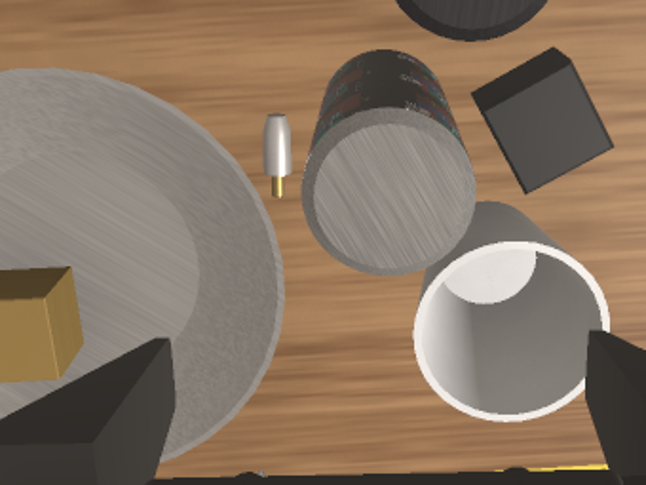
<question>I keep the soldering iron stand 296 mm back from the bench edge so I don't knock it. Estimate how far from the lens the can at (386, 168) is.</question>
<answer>283 mm</answer>
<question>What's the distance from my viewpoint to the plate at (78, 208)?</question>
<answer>430 mm</answer>
